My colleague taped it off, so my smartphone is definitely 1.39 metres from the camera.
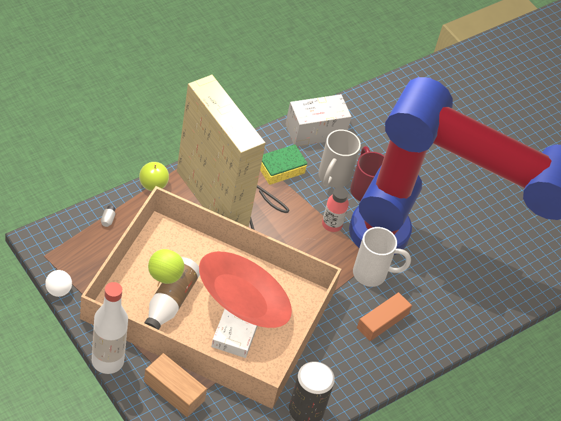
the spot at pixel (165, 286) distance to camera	2.67 metres
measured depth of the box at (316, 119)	2.96 metres
